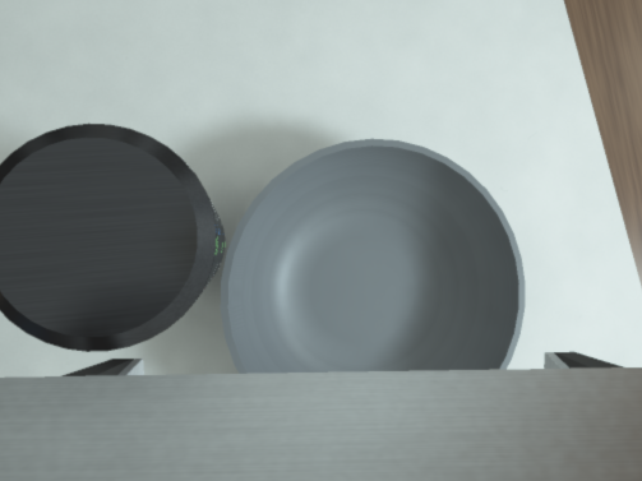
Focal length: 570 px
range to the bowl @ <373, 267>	274 mm.
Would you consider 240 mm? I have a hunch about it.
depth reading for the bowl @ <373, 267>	274 mm.
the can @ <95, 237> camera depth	131 mm.
